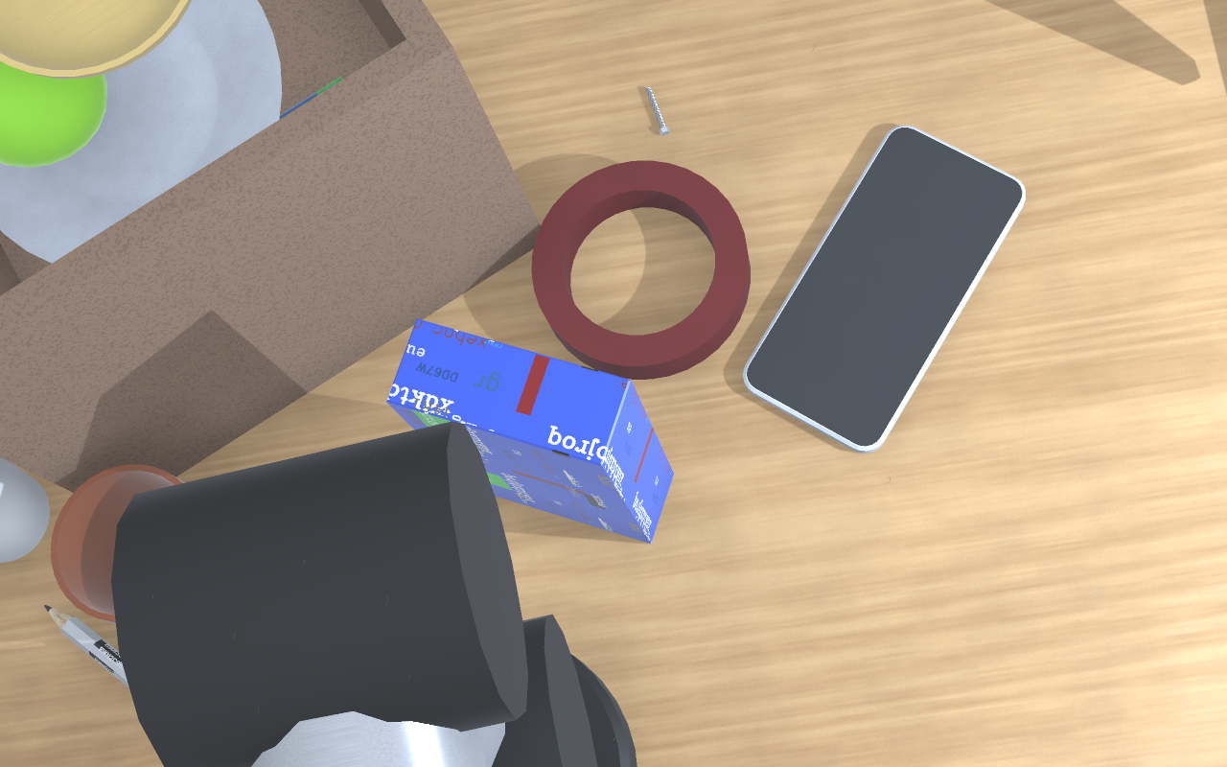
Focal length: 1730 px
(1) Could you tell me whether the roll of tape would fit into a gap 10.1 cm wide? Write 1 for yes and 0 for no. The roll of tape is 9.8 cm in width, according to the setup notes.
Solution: 1.
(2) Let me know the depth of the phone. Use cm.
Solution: 78.1
